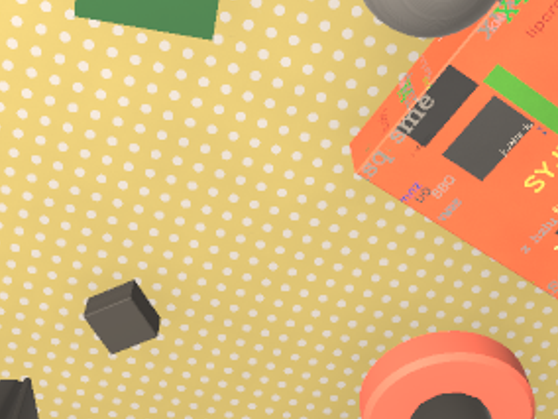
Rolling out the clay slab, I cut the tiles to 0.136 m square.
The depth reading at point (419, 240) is 0.413 m.
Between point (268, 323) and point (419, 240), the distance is 0.087 m.
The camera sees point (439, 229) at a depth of 0.41 m.
